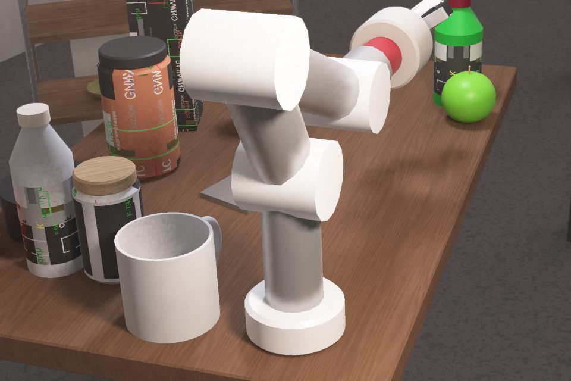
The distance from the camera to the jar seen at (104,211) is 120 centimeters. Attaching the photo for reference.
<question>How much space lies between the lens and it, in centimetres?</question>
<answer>120</answer>
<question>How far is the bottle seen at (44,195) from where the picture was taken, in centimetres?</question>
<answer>122.2</answer>
